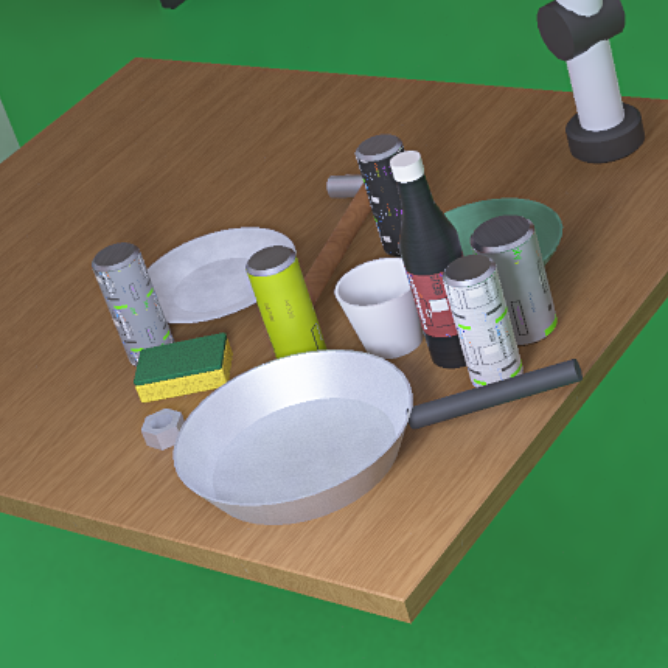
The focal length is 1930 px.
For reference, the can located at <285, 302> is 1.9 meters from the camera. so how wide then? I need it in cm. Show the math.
Depth = 190.0 cm (your figure)
Endpoints: (260, 309), (307, 294)
Span in pixels = √((307 - 260)² + (309 - 294)²) = 49 px
Physical span = depth × span in pixels / focal length = 190.0 × 49 / 1930 = 4.8 cm
